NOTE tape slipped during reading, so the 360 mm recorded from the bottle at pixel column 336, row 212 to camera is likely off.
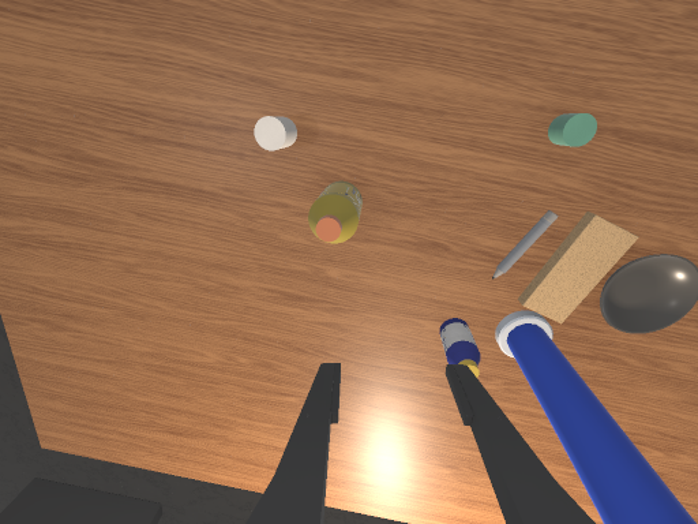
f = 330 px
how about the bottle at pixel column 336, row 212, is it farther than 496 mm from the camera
No.
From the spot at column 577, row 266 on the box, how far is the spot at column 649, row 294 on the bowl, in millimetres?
145 mm.
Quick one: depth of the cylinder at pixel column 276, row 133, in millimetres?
430 mm.
